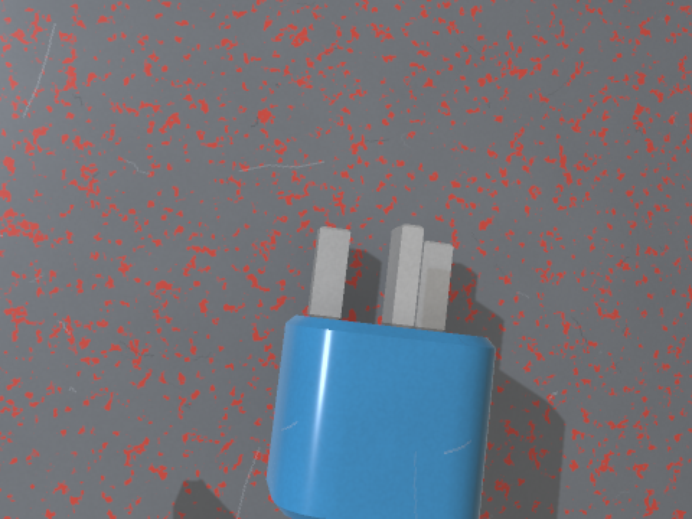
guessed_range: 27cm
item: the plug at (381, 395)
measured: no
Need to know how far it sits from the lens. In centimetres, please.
11.7cm

